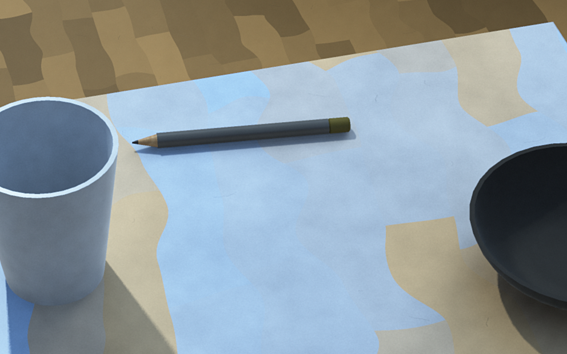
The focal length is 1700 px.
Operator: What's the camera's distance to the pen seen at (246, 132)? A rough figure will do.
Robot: Close to 1.08 m.
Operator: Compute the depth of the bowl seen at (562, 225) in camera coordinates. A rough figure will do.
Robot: Estimated at 1.03 m.
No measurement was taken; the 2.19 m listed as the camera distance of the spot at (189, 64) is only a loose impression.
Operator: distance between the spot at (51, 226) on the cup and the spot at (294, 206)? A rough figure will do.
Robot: I'd say 0.18 m.
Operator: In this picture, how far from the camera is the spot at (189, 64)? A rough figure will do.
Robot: Its depth is about 2.13 m.
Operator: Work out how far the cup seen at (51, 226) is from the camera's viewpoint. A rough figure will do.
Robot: The camera is 0.93 m from the cup seen at (51, 226).
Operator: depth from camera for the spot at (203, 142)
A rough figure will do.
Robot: 1.08 m, roughly.
